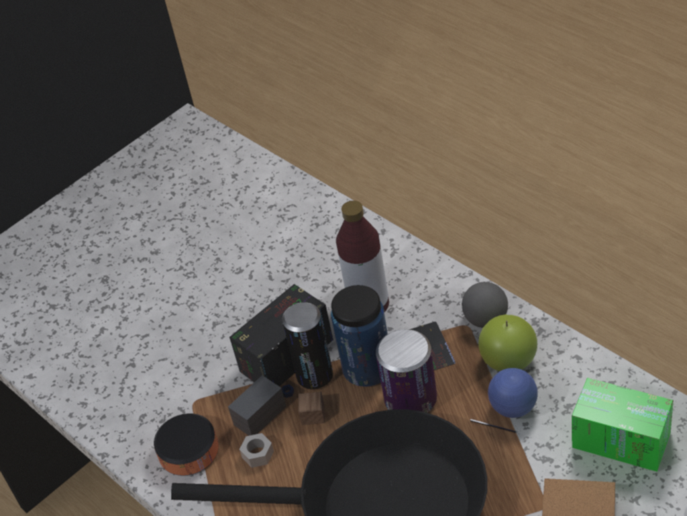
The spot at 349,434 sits 1.72 m from the camera.
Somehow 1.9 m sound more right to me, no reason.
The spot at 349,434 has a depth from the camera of 1.72 m.
